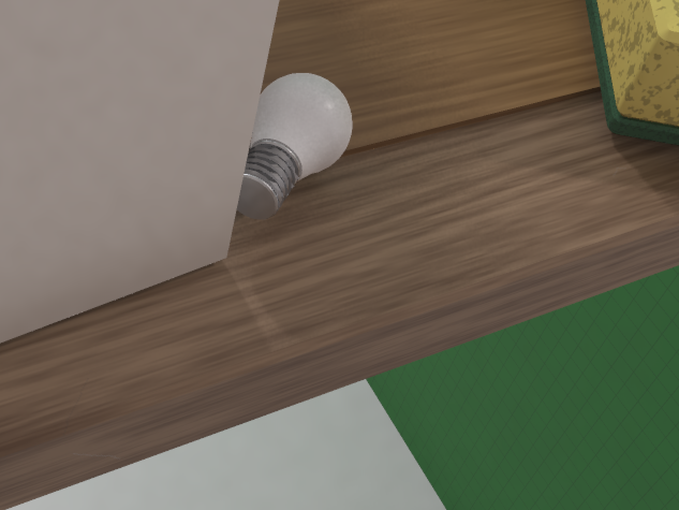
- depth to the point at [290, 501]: 1.092m.
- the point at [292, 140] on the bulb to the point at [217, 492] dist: 0.872m.
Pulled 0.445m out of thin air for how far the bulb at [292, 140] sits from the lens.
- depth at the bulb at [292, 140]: 0.258m.
